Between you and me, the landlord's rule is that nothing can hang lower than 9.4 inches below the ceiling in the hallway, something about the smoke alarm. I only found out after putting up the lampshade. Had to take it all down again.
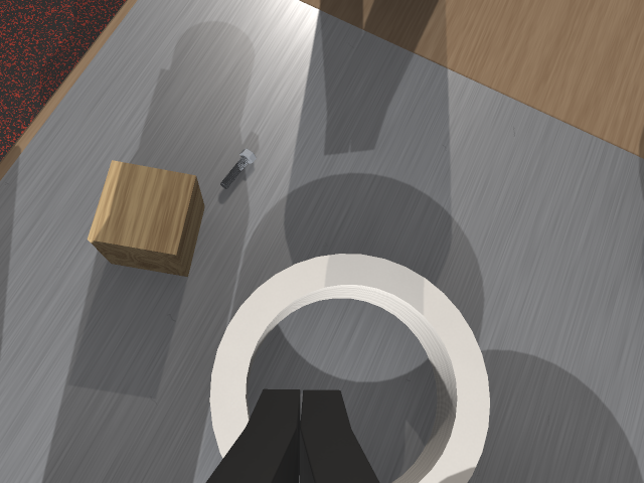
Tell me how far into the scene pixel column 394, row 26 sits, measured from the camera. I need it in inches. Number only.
10.8
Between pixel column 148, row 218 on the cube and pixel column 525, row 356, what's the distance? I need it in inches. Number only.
6.4
